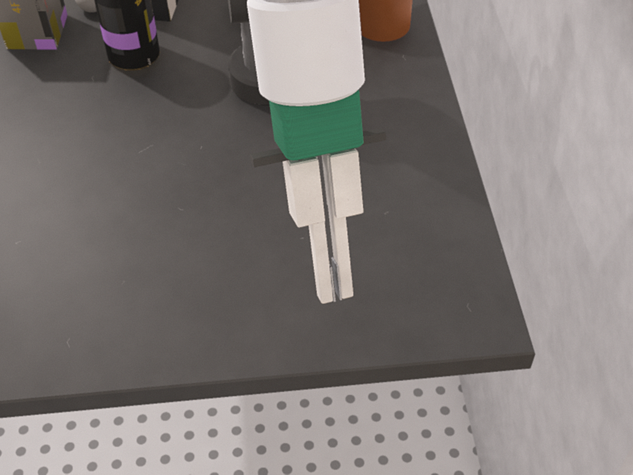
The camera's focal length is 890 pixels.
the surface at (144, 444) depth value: 182 centimeters.
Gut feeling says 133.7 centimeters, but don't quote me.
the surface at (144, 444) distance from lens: 182 centimeters.
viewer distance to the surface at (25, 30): 112 centimeters.
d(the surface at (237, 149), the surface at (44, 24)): 31.3 centimeters.
